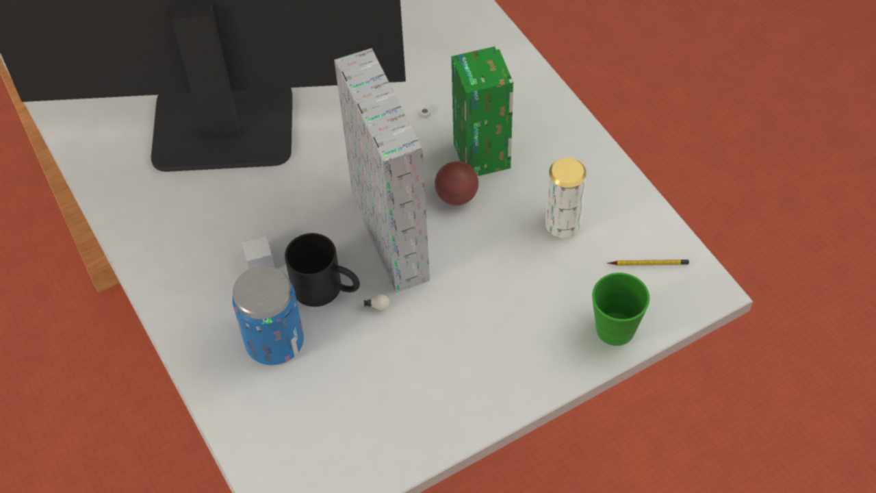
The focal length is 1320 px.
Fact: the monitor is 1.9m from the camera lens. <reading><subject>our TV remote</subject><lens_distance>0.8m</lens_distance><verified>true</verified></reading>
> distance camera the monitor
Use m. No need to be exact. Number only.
1.9
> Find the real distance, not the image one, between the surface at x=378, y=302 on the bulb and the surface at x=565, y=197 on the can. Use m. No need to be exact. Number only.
0.3
